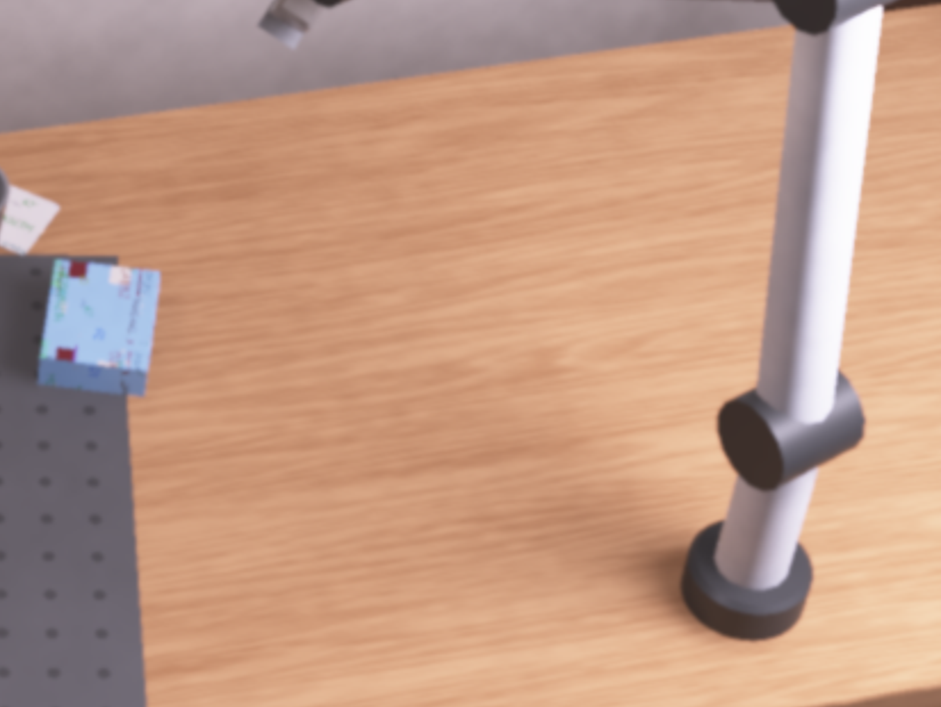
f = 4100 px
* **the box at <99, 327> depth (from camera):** 2.69 m.
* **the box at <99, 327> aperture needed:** 0.07 m.
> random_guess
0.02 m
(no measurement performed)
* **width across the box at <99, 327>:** 0.07 m.
